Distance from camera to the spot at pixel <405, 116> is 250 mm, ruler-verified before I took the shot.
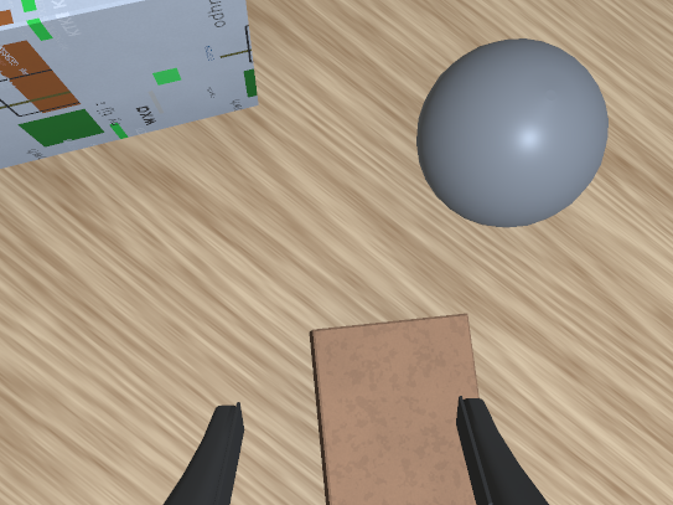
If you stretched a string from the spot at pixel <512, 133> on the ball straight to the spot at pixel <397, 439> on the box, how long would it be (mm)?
113
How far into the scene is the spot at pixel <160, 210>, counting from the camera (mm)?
233
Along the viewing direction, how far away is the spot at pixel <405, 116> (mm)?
250
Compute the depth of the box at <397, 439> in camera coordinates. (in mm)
191
